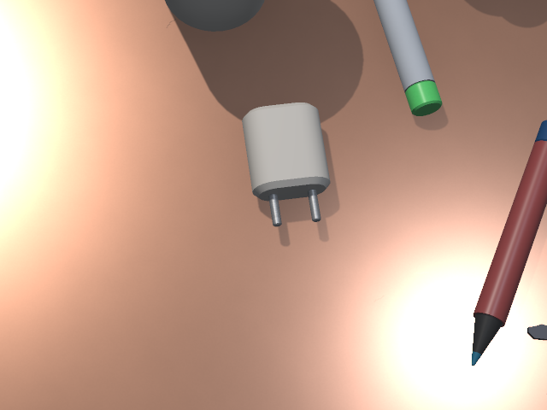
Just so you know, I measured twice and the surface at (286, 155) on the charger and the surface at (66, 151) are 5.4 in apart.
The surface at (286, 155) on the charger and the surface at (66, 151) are 5.4 in apart.
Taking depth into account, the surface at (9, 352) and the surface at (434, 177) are 10.9 in apart.
